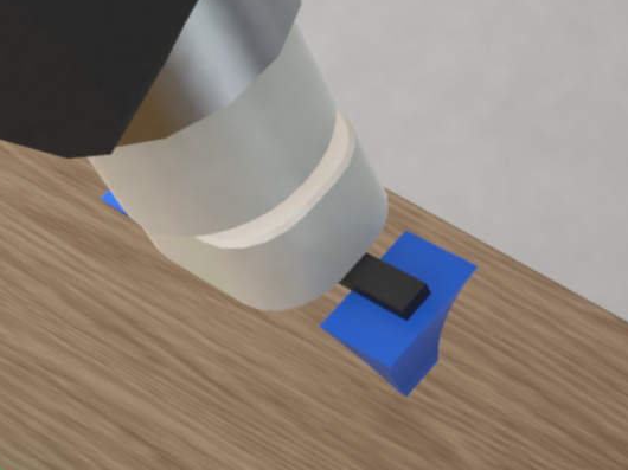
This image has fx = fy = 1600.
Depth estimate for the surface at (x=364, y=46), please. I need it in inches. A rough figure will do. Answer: 71 in
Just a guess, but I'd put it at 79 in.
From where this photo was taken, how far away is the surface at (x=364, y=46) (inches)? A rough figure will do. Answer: 71 in
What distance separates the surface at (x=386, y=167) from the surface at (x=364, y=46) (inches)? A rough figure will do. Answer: 6 in
